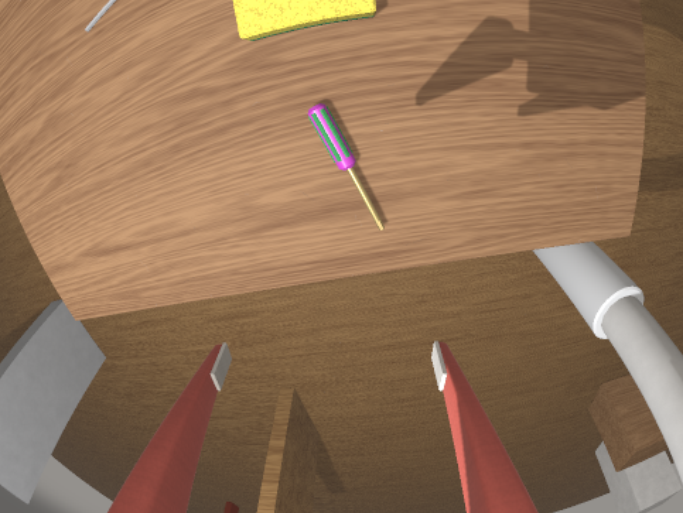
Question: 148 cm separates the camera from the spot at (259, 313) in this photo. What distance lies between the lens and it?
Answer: The depth is 148 cm.

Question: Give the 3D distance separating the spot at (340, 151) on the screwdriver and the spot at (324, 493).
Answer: Straight line: 319.4 cm.

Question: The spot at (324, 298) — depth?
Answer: It's 142.1 cm away.

